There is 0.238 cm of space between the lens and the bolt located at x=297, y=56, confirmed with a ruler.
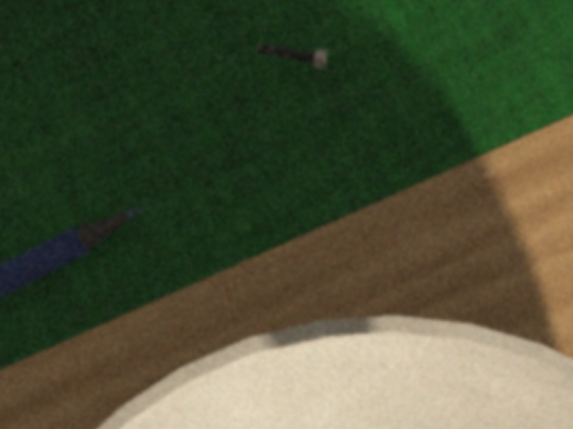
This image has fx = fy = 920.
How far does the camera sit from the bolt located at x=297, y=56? 0.238 cm can't be right. It looks like about 0.238 m.
